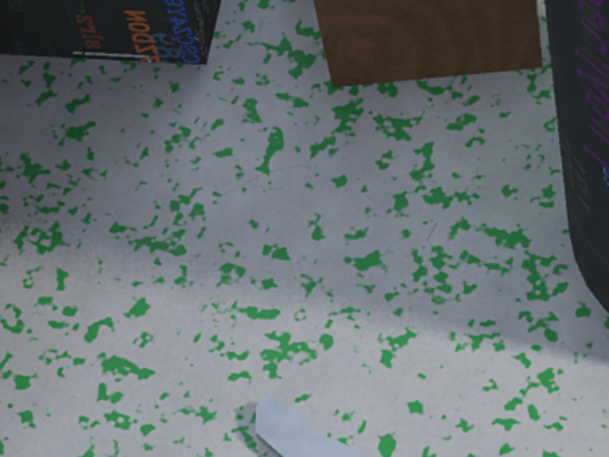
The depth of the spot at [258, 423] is 375 mm.
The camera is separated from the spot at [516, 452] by 370 mm.
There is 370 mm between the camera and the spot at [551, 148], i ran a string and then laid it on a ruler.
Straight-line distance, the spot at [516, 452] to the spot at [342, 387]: 26 mm.
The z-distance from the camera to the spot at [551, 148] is 370 mm.
